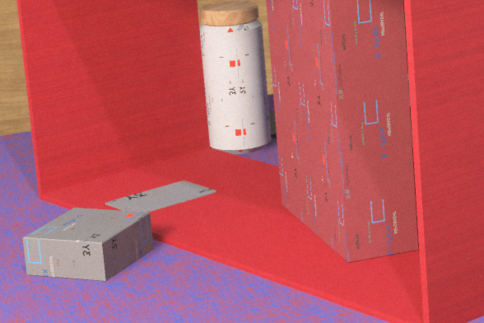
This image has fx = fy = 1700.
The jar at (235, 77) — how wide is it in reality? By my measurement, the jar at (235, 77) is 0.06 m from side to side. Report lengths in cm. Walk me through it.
Real span = 6.0 cm (from the question)
So the width is 6.0 cm.
